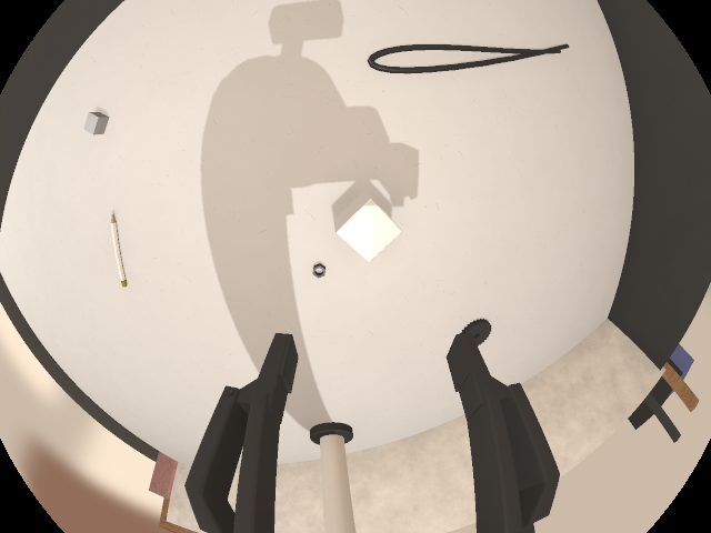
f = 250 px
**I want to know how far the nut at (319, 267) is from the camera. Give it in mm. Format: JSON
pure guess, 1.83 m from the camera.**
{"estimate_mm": 254}

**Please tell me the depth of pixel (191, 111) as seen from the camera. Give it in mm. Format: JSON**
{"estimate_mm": 168}

